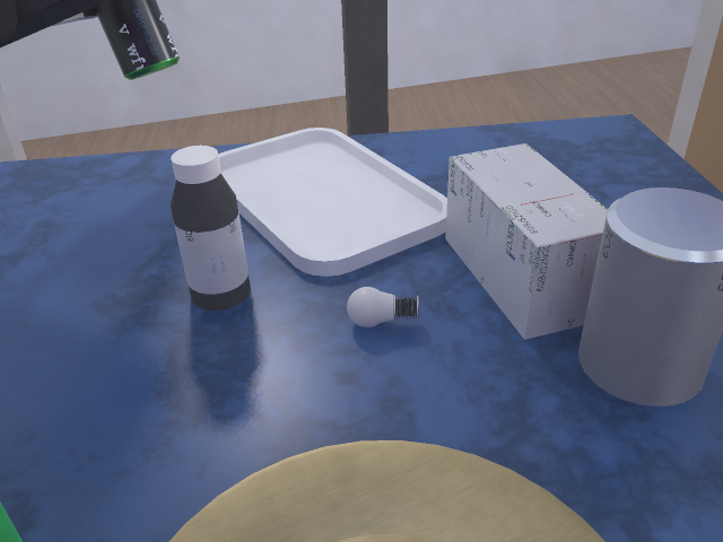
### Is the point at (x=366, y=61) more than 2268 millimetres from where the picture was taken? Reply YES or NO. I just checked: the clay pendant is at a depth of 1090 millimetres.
NO

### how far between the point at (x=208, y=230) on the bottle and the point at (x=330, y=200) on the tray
178 millimetres

